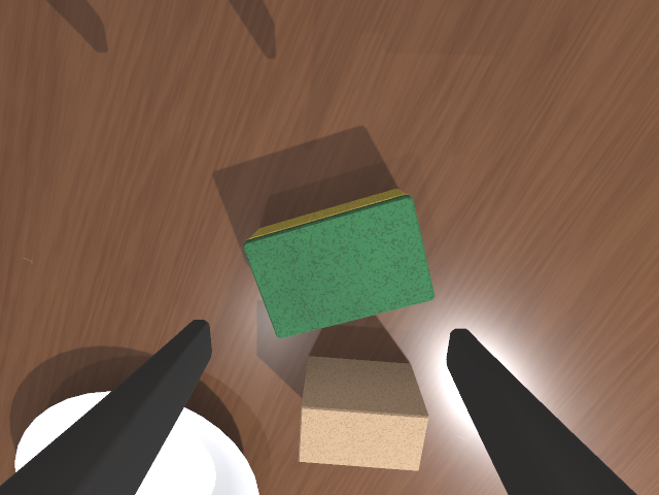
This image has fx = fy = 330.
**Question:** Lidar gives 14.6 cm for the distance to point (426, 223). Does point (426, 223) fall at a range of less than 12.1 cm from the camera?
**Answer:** no

